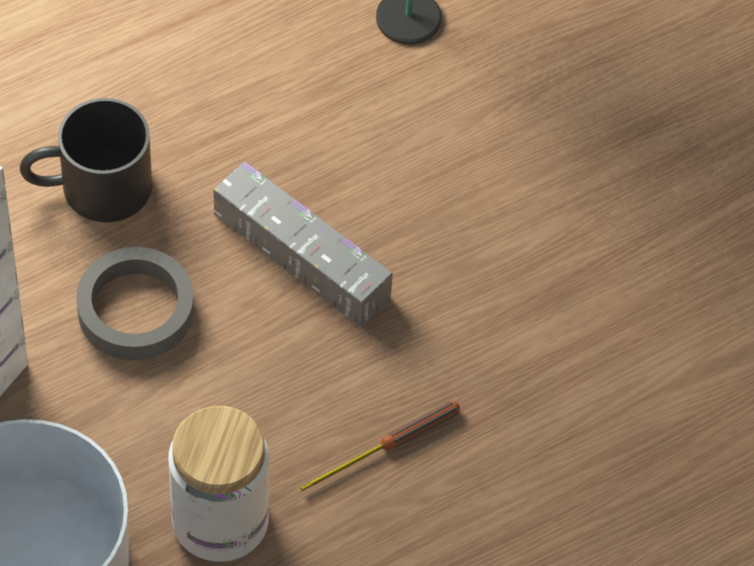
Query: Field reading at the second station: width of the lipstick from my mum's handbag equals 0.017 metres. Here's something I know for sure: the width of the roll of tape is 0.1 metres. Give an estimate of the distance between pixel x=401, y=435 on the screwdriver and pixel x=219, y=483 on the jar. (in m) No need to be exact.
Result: approximately 0.2 metres
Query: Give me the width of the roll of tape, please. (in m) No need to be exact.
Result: 0.1 metres
